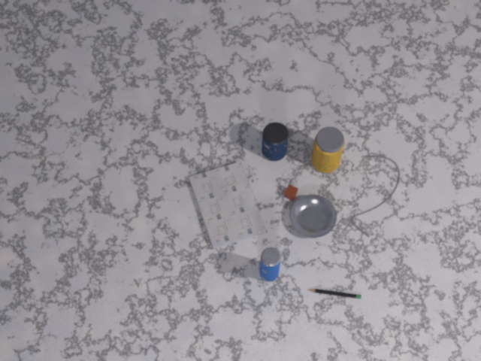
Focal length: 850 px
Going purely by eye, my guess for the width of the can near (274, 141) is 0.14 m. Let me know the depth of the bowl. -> 2.4 m.
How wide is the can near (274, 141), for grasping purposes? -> 0.07 m.
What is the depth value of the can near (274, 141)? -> 2.38 m.
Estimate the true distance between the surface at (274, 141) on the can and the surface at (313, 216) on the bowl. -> 0.24 m.
